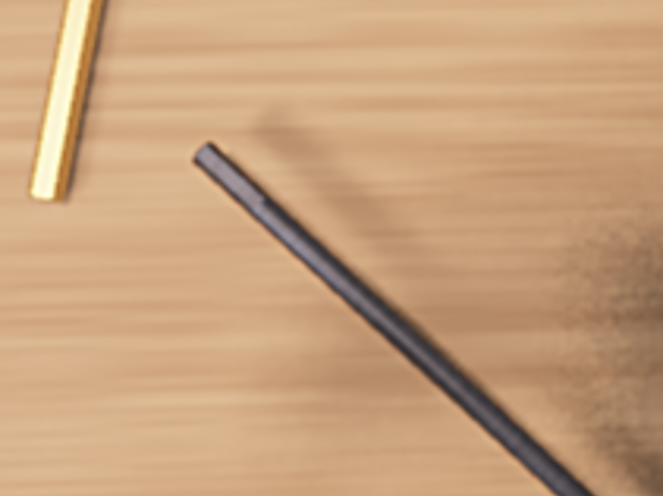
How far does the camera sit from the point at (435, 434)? 18.2cm.
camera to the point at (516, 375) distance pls 18.2cm.
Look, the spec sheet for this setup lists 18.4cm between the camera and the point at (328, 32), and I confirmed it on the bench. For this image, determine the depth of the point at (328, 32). 18.4cm.
